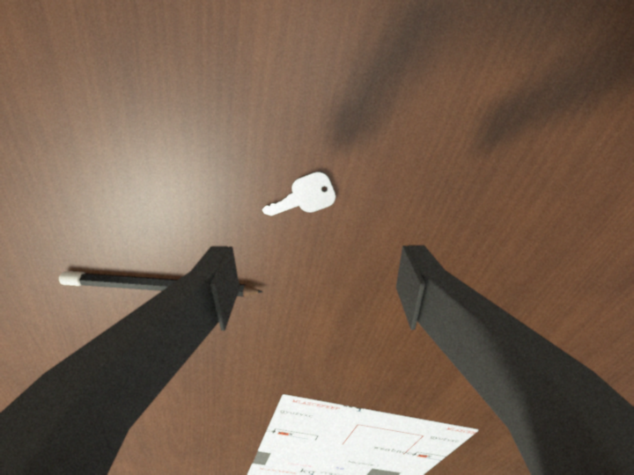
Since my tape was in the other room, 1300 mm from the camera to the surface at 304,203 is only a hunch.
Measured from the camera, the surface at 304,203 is 169 mm away.
